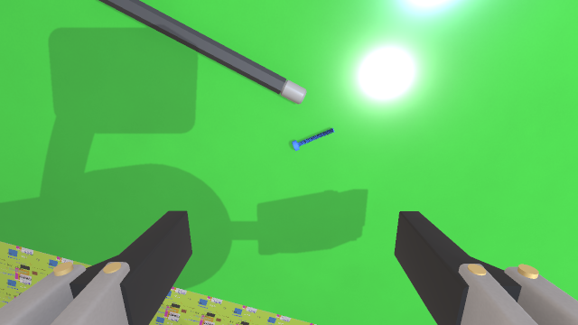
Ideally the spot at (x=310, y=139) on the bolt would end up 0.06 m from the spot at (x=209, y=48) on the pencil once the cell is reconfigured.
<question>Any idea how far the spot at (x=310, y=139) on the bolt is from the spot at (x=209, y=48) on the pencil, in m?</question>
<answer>The 3D distance between the spot at (x=310, y=139) on the bolt and the spot at (x=209, y=48) on the pencil comes to 0.07 m.</answer>
